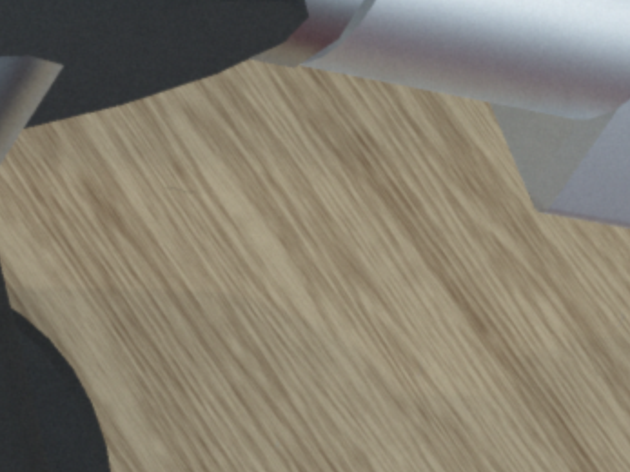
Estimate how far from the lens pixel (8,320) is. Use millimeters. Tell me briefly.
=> Maybe 1063mm.
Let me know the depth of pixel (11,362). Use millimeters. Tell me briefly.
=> About 1055mm.
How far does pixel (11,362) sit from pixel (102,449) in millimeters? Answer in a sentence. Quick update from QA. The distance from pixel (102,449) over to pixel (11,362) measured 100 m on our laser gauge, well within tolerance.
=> I think there's been a mix-up: it looks like 100mm, not 100 m.
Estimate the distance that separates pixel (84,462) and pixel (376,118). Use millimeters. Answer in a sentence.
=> It's about 139mm.
